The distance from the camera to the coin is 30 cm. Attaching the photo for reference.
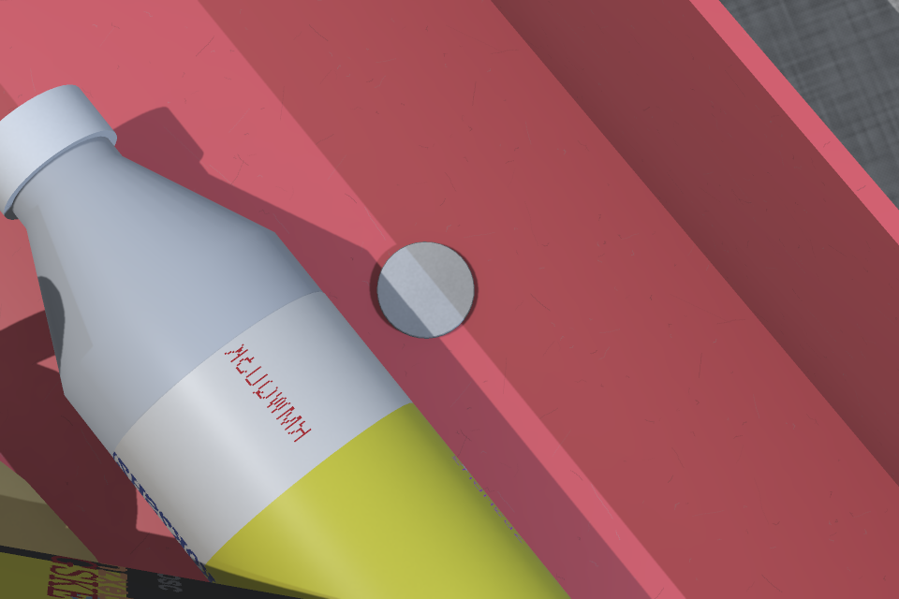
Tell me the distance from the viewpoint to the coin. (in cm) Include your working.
Depth ≈ 30.0 cm, as given
So the depth is 30.0 cm.
